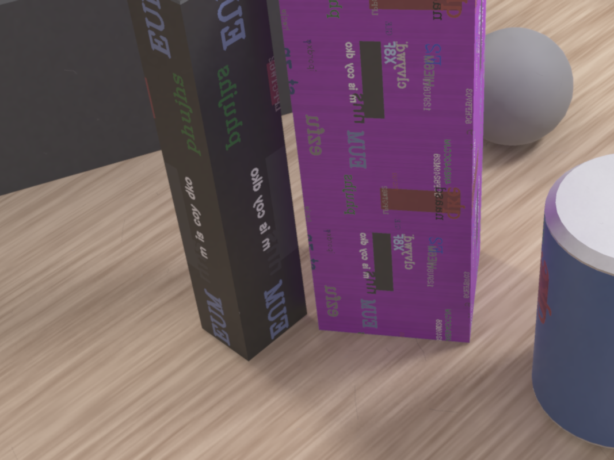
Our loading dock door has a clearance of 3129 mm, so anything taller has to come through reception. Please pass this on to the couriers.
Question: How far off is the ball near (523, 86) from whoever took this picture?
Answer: 578 mm.

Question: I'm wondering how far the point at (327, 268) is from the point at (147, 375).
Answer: 104 mm.

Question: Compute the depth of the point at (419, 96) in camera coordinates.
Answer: 423 mm.

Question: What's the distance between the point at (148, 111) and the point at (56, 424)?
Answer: 211 mm.

